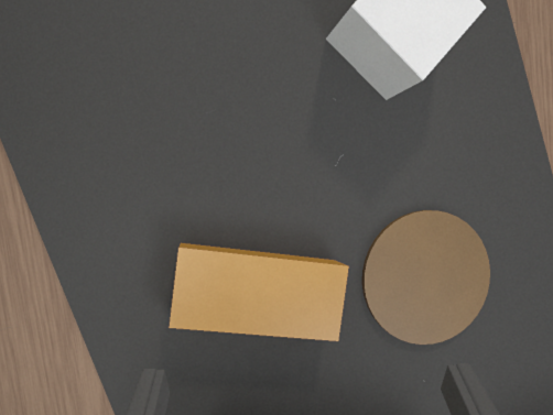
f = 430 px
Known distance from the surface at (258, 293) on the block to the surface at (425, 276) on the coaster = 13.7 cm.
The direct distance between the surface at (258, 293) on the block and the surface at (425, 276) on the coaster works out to 13.7 cm.
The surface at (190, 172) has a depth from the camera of 30.3 cm.
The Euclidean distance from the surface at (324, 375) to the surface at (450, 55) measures 26.4 cm.
